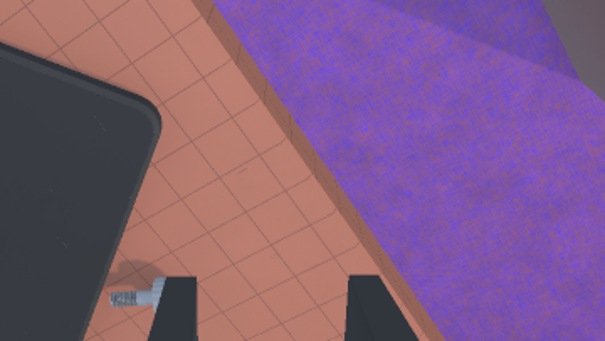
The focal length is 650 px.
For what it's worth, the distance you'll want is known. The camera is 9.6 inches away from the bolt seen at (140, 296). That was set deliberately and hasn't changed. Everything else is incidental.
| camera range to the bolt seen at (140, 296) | 9.6 inches |
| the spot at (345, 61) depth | 46 inches |
